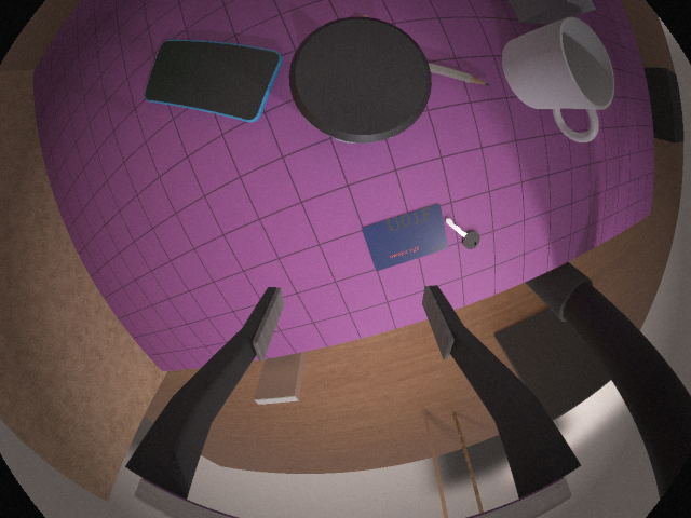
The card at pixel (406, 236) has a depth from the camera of 0.25 m.
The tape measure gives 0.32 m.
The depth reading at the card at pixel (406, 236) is 0.32 m.
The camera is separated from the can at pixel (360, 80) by 0.12 m.
